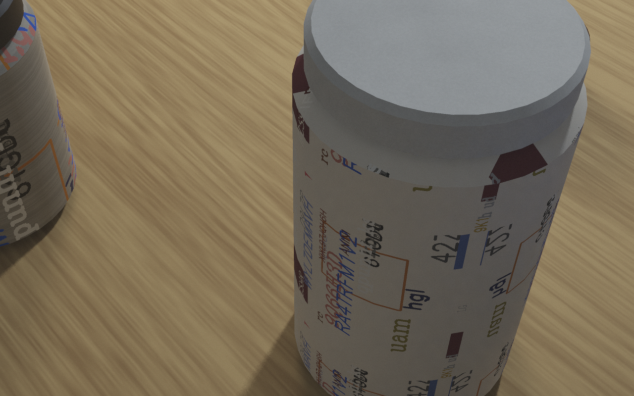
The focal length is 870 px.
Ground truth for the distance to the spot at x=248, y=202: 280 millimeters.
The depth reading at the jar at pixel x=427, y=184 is 159 millimeters.
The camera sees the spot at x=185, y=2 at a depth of 354 millimeters.
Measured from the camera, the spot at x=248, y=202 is 280 millimeters away.
